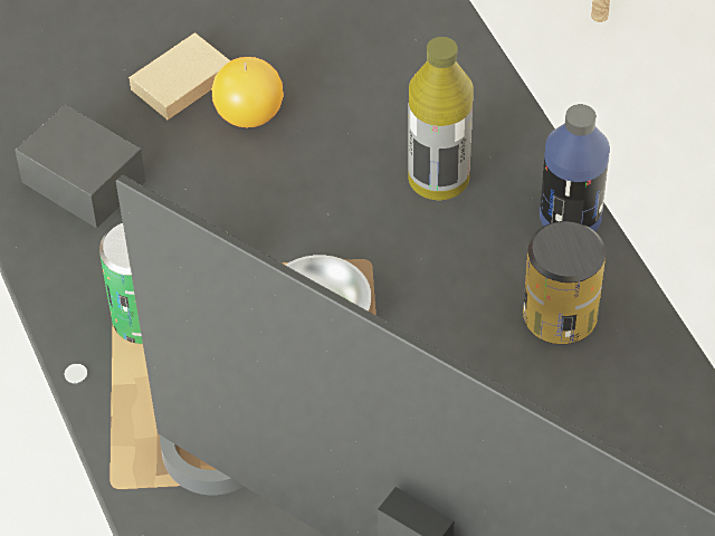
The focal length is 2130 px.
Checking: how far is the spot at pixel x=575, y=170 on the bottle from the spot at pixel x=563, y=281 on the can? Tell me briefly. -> Just about 14cm.
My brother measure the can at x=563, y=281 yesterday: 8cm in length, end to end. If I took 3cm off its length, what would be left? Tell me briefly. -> That comes to 5cm.
